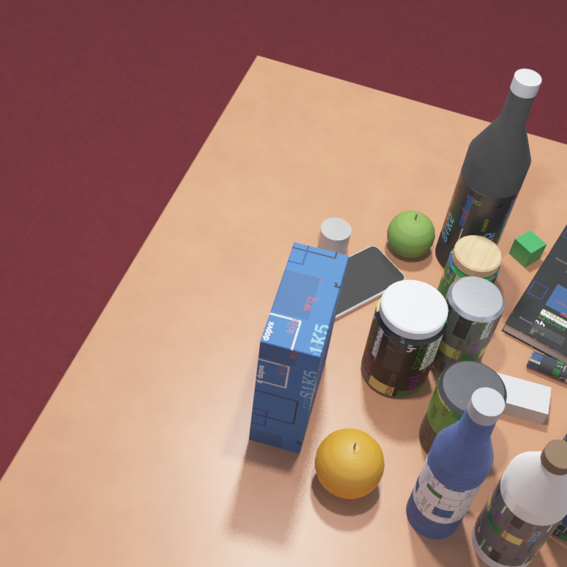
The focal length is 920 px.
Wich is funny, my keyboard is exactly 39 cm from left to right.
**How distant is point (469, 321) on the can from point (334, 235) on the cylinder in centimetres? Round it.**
About 25 cm

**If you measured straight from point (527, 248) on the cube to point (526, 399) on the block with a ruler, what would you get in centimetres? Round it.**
About 23 cm

